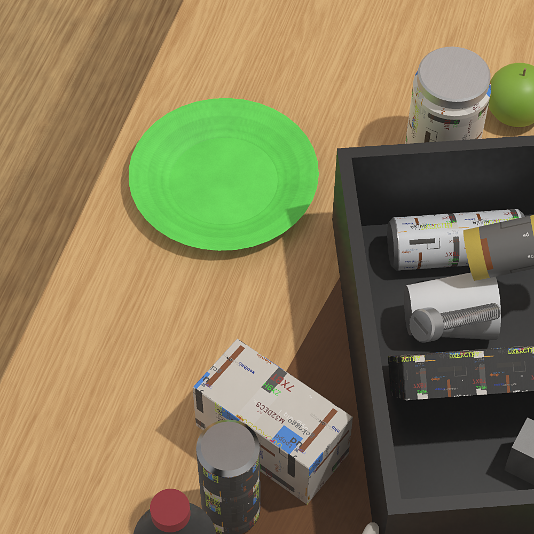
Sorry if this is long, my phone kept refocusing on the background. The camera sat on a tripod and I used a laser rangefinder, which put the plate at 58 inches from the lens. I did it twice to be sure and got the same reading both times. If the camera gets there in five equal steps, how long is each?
11.6 inches
